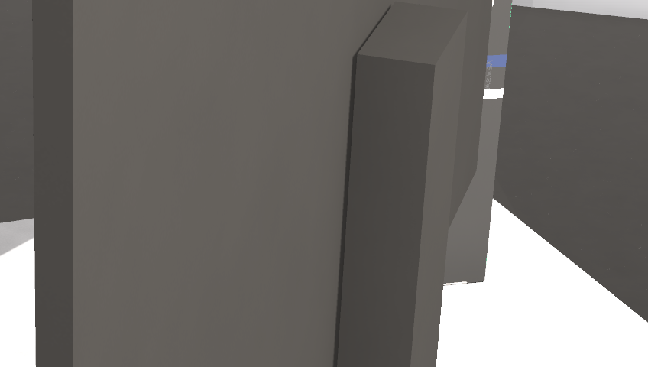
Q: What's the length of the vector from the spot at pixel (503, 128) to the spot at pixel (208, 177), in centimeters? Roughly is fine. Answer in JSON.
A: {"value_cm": 328}
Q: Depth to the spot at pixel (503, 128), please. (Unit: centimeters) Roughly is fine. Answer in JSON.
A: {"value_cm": 371}
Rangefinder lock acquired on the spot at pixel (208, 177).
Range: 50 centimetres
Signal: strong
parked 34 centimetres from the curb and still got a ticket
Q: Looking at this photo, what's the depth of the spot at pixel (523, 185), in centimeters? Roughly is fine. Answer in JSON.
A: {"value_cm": 379}
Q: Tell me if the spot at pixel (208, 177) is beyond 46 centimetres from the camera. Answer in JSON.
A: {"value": true}
